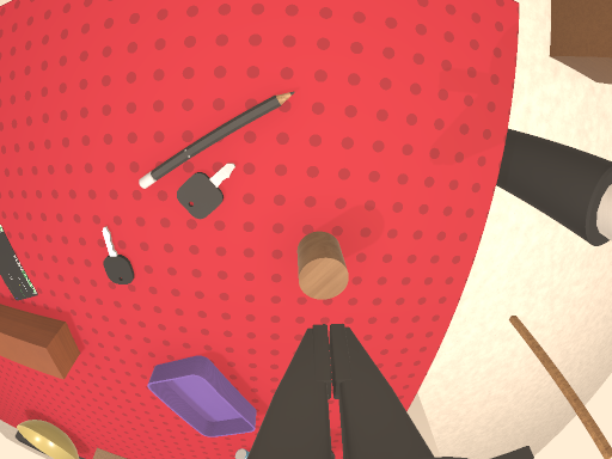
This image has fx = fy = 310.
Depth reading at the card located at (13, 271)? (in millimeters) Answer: Roughly 224 mm.
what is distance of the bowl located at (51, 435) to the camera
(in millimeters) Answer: Roughly 330 mm.
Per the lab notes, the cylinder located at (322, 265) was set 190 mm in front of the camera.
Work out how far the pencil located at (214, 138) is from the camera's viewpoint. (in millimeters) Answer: Roughly 184 mm.
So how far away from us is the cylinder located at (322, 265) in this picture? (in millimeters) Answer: 190 mm.
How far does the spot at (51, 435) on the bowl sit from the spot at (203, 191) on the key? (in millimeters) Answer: Roughly 567 mm.
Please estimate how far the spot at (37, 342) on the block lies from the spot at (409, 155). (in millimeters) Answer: Roughly 382 mm.
